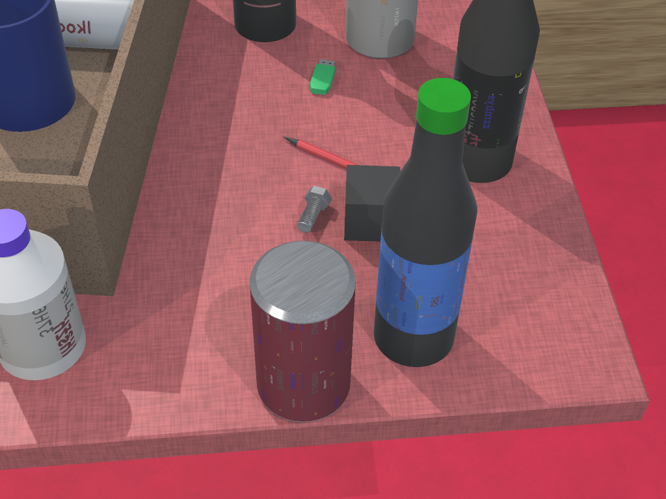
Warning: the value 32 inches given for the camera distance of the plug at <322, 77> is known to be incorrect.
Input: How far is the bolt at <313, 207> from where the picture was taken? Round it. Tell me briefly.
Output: Estimated at 33 inches.
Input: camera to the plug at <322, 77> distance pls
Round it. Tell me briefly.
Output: Close to 37 inches.
